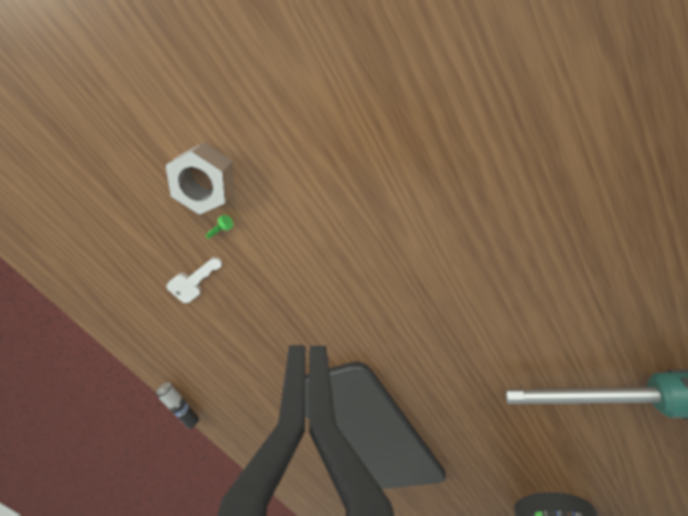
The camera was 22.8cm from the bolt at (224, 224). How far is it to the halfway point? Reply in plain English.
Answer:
Going by the figure you gave, it's 11.4cm.
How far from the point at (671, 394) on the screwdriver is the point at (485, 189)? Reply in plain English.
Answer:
From the point at (671, 394) on the screwdriver to the point at (485, 189) it is 16.6cm.
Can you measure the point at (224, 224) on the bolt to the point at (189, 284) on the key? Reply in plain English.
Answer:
Between the point at (224, 224) on the bolt and the point at (189, 284) on the key, the distance is 6.7cm.
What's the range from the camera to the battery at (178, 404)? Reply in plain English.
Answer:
The depth of the battery at (178, 404) is 34cm.
